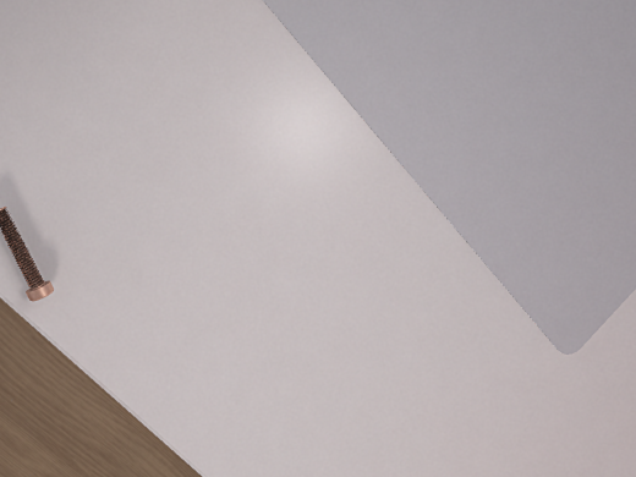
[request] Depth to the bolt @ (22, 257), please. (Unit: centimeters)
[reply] Approx. 18.9 centimetres
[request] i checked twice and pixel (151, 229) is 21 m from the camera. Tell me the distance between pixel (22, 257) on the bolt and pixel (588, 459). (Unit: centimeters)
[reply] Approx. 29.2 centimetres
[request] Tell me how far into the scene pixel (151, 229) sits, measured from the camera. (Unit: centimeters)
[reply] Roughly 21 centimetres. The 21 m figure must have the wrong number or unit.
